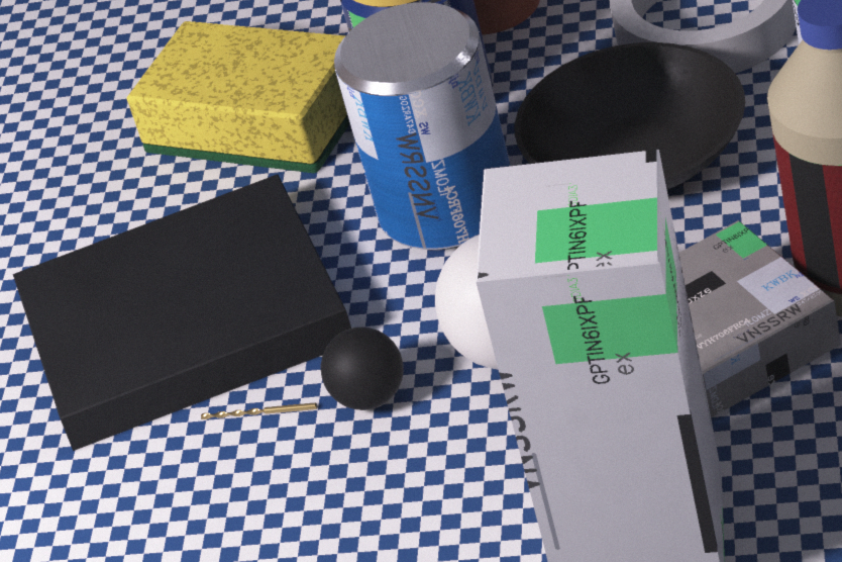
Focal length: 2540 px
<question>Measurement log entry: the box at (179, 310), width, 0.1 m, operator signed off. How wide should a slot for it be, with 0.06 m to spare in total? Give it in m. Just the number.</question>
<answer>0.16</answer>
